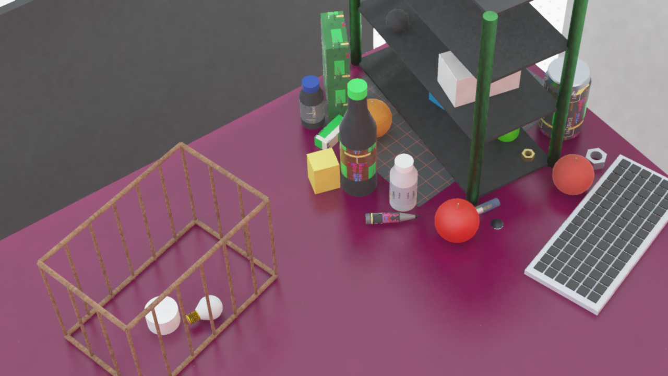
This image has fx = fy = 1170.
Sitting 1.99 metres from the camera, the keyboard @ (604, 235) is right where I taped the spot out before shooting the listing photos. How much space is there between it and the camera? 1.99 metres
